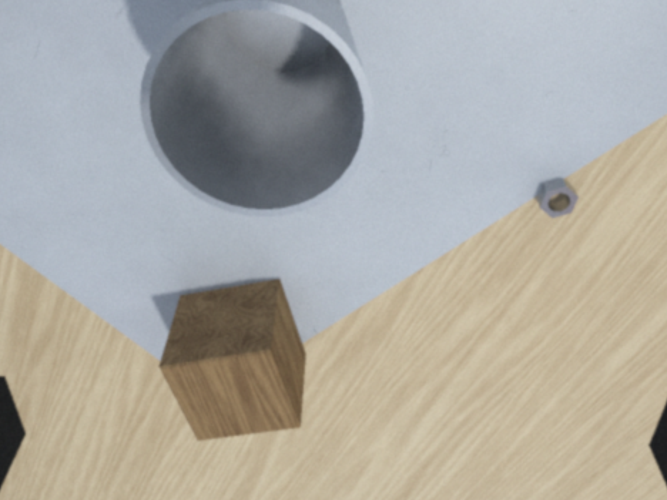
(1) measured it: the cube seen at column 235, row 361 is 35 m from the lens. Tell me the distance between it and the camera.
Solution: I think there's been a mix-up: it looks like 35 centimeters, not 35 m.
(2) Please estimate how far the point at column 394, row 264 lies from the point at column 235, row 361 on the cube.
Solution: My estimate is 10 centimeters.
